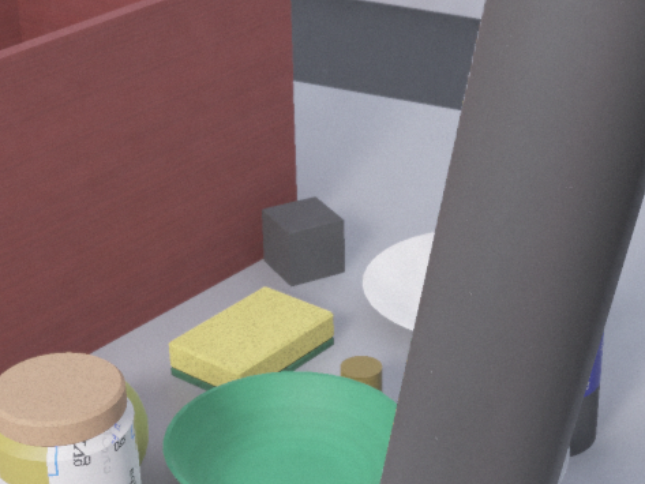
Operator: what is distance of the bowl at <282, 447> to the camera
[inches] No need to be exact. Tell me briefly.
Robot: That's 36 inches.
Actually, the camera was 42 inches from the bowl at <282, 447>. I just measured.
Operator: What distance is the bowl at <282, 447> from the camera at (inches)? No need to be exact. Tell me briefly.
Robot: That's 42 inches.
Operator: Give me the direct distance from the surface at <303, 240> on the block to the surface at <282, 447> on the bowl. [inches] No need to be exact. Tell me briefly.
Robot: Straight line: 10 inches.
